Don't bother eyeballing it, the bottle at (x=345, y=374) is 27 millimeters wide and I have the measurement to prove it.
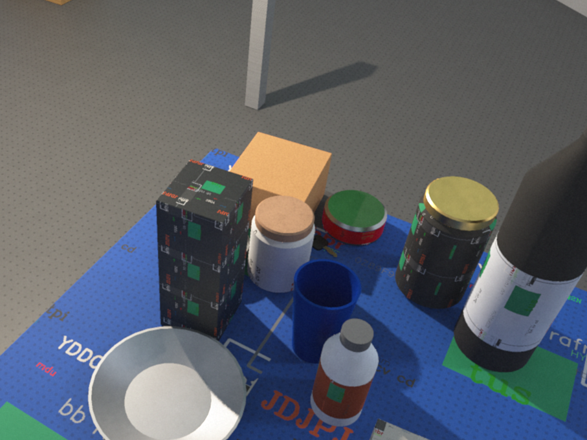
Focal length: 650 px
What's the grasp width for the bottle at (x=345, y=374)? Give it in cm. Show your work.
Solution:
True size = 2.7 cm (from the question)
So the width is 2.7 cm.
